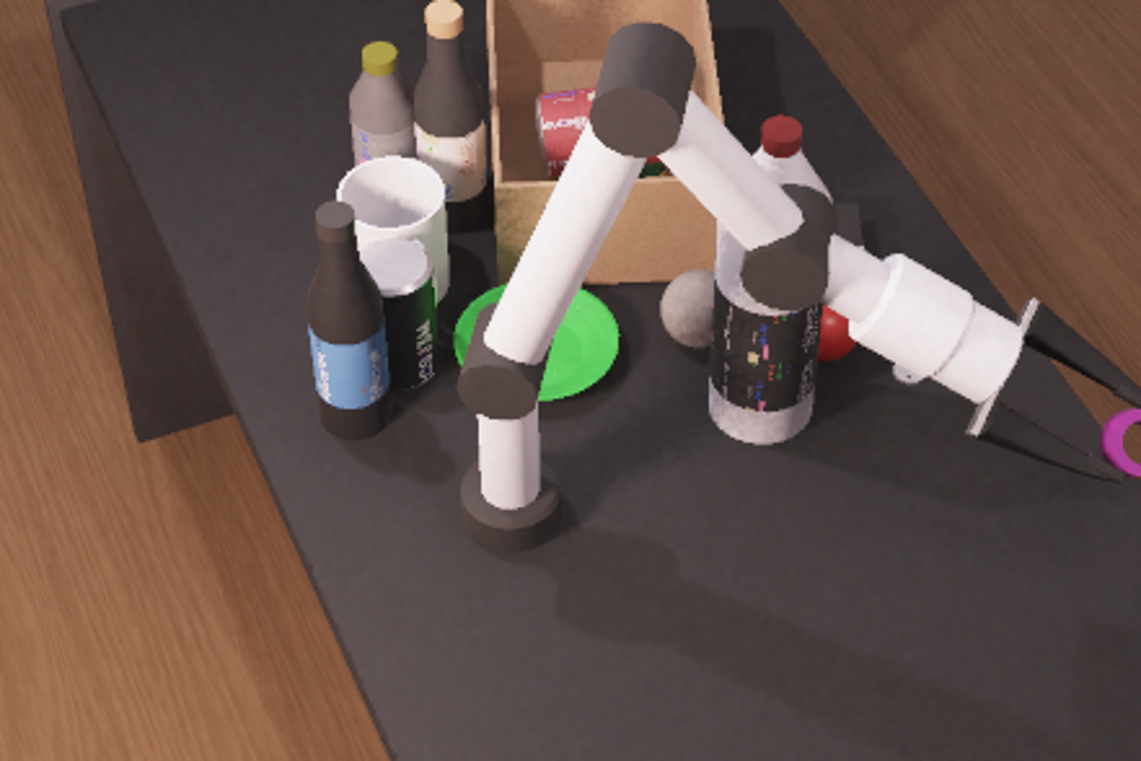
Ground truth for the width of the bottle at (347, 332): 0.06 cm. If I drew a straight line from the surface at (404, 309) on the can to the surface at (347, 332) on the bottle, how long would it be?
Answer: 0.07 m
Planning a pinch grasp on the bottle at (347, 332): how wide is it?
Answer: Roughly 0.06 m. The 0.06 cm figure must have the wrong number or unit.
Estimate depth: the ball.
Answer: 2.05 m
